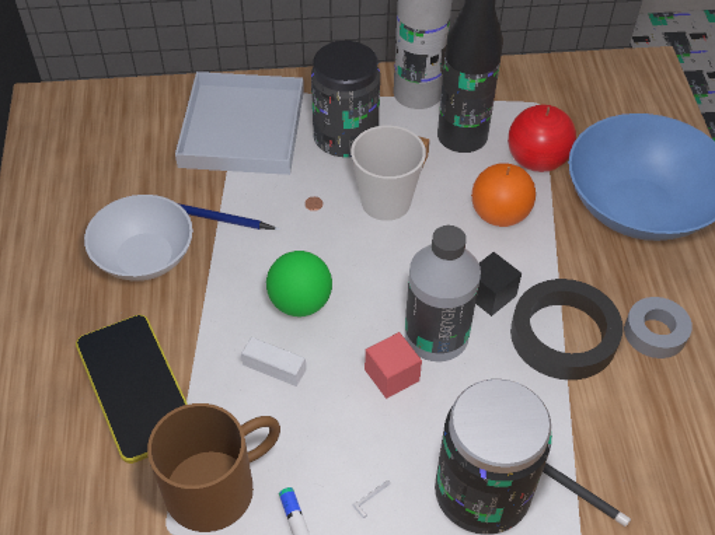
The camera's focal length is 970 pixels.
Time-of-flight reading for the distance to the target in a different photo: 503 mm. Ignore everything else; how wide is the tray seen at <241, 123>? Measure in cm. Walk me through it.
Depth ~ 114.7 cm
Edges: (184, 119), (298, 126)
Apparent span = sqrt((298 - 184)**2 + (126 - 119)**2) = 114 px
Physical span = depth * apparent span / focal length = 114.7 * 114 / 970 = 13.5 cm
